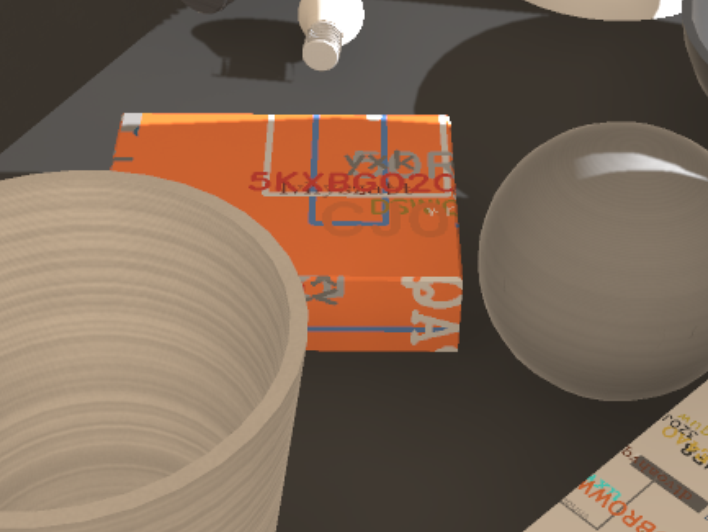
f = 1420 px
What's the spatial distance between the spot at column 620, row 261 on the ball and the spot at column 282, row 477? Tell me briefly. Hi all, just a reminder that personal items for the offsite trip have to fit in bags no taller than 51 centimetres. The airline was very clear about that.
Around 10 centimetres.
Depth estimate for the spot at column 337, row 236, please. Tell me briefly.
Around 35.8 centimetres.
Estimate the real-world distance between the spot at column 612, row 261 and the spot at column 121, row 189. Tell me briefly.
~10.9 centimetres
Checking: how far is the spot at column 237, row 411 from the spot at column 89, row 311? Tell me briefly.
Around 3.6 centimetres, point to point.
